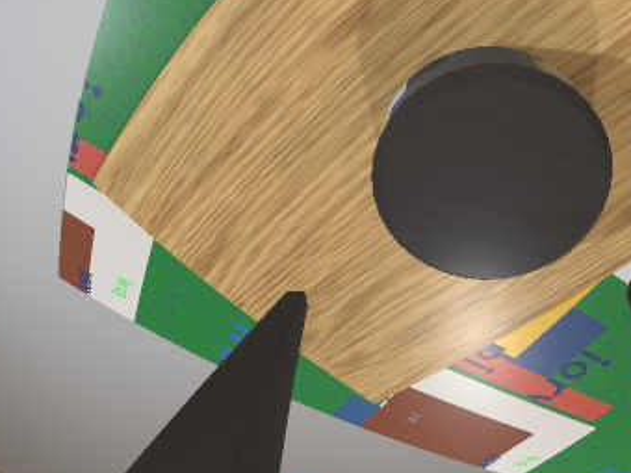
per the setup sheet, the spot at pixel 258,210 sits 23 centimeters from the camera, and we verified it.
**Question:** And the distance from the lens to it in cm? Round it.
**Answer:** 23

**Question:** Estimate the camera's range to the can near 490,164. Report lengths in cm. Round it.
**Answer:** 15

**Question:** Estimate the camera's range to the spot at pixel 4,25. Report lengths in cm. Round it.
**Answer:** 92

